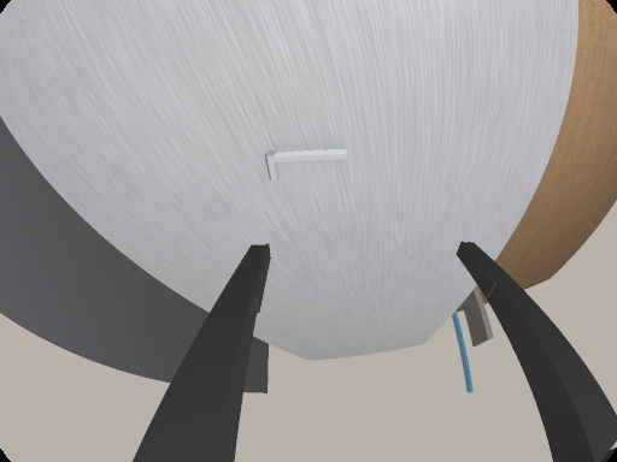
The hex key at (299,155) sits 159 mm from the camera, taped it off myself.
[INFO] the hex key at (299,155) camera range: 159 mm
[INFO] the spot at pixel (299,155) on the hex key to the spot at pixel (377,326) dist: 522 mm
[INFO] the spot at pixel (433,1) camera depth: 74 mm
